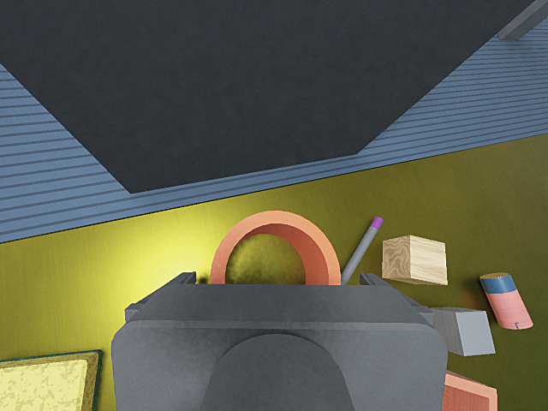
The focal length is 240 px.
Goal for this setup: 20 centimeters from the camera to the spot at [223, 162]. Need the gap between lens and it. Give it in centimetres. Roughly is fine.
approx. 81 centimeters
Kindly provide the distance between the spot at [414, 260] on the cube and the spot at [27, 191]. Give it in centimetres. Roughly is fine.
approx. 108 centimeters
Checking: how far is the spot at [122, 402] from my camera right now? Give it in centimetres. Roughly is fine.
approx. 8 centimeters
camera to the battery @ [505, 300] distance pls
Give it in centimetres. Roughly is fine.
approx. 24 centimeters
